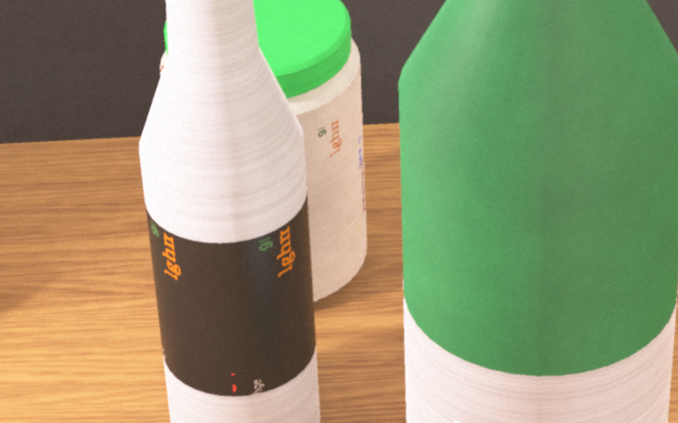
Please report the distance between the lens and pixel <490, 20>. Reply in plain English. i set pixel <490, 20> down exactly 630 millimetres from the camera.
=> The camera sees pixel <490, 20> at a depth of 630 millimetres.
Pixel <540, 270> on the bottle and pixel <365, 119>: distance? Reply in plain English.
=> A string stretched from pixel <540, 270> on the bottle to pixel <365, 119> would measure 470 millimetres.
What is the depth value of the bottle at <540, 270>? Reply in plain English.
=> The bottle at <540, 270> has a depth from the camera of 653 millimetres.
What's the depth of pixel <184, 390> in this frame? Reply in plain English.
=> Pixel <184, 390> sits 856 millimetres from the camera.
